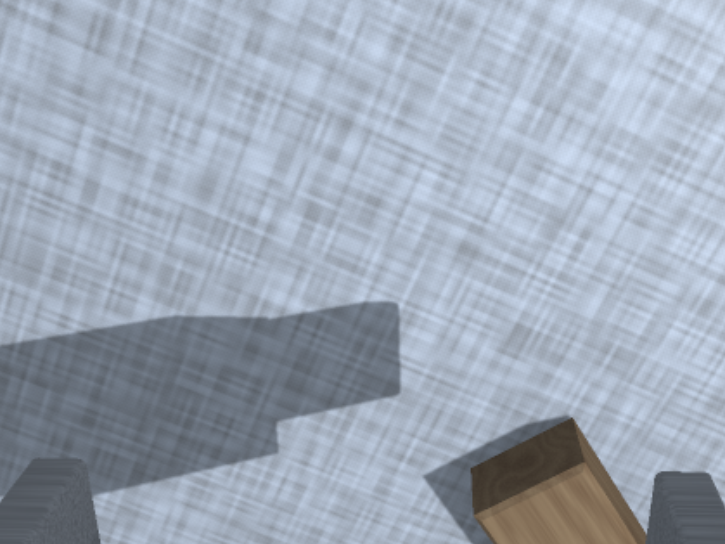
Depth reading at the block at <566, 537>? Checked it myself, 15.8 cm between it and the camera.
15.8 cm.
